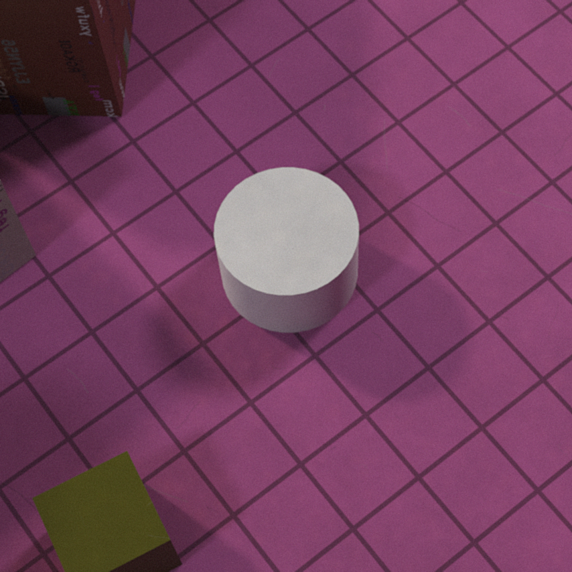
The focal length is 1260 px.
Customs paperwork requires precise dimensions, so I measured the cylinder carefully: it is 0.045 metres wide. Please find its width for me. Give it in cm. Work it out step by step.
Actual size ≈ 4.5 cm, as given
There's nothing to calculate: the width is 4.5 cm.
